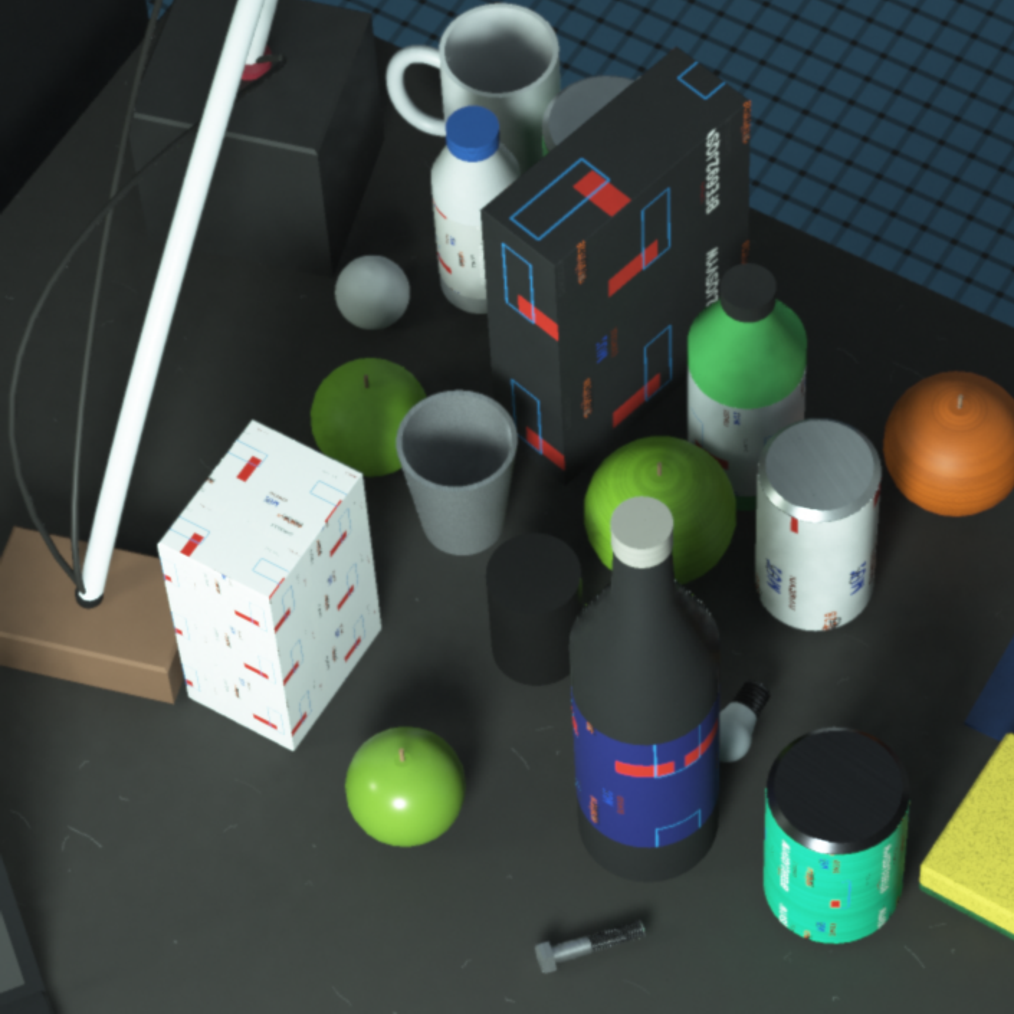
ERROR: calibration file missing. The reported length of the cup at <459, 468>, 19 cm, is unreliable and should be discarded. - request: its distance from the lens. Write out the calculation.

True size ~ 9.4 cm
Edge pixels: (457, 391), (457, 554)
Size in pixels = 554 - 391 = 163 px
Focal length ~ 4220 px
Depth = focal length * true size / size in pixels = 4220 * 9.4 / 163 = 243.4 cm
